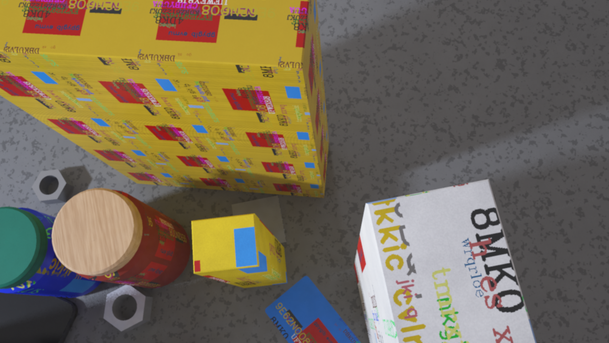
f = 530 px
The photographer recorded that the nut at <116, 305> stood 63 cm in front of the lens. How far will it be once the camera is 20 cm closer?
43 cm
